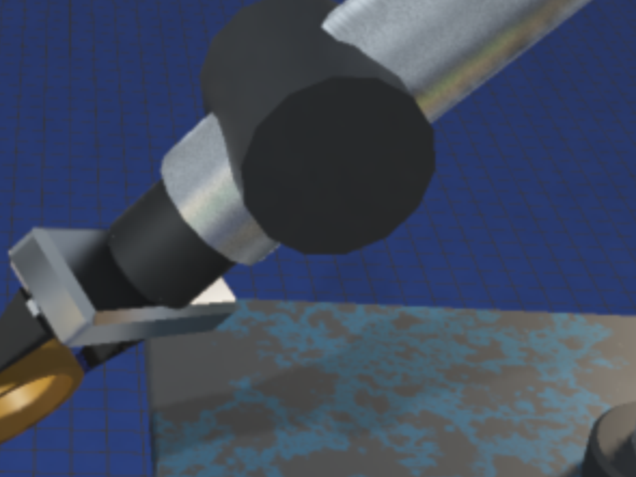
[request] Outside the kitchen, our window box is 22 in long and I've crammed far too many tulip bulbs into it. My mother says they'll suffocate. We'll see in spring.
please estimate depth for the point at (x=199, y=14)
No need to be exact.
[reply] 138 in
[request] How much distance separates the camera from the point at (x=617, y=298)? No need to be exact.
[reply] 104 in
